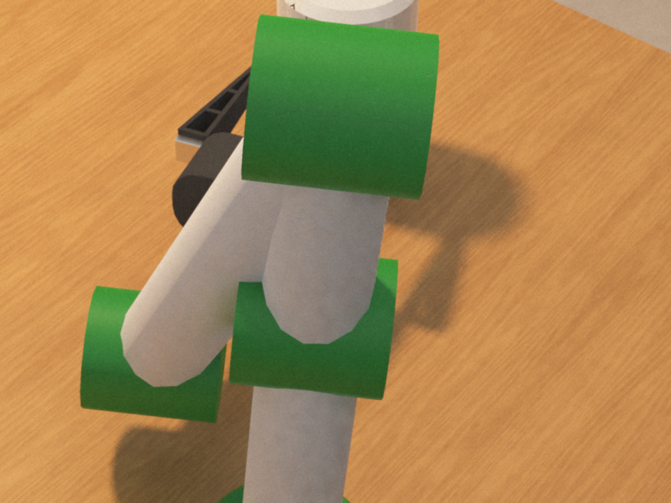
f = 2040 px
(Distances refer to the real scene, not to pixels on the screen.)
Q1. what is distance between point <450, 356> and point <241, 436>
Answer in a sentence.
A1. As the crow flies, point <450, 356> to point <241, 436> is 5.8 inches.

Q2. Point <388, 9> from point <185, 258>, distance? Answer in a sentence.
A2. Point <388, 9> and point <185, 258> are 13.1 inches apart.

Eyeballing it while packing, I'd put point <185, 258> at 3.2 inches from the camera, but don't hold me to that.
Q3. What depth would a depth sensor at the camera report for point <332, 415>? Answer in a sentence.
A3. Seen from the camera, point <332, 415> lies at a depth of 38.7 inches.

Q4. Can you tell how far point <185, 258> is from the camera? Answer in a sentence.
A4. The range from the camera to point <185, 258> is 37.8 inches.

